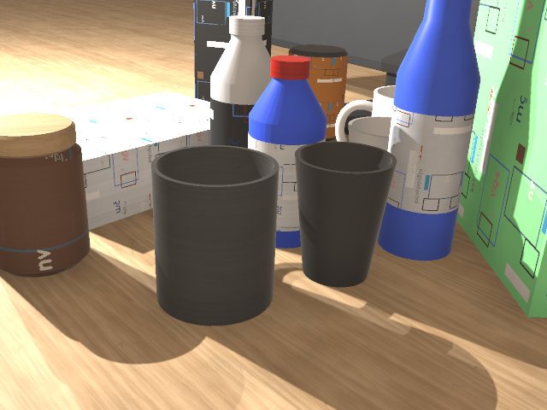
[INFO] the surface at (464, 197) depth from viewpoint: 51.9cm
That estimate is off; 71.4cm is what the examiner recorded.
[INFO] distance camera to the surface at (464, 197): 71.4cm
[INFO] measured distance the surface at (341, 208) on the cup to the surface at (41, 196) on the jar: 27.2cm
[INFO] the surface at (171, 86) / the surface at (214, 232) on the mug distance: 98.6cm
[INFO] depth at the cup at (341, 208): 53.8cm
